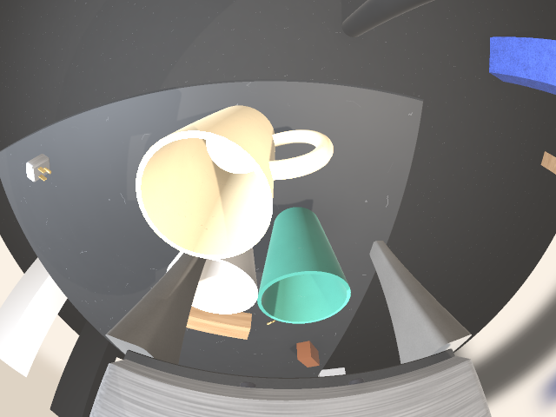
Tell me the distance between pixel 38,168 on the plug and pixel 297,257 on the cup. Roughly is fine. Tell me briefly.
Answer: Somewhere around 35 centimetres.
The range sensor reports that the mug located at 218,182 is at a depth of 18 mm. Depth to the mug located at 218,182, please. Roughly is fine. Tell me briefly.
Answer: It looks closer to 18 centimetres, so I'd double-check that 18 mm.
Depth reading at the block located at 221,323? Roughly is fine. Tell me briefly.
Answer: Its depth is about 30 centimetres.
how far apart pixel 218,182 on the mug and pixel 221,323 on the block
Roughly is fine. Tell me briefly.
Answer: approx 24 centimetres
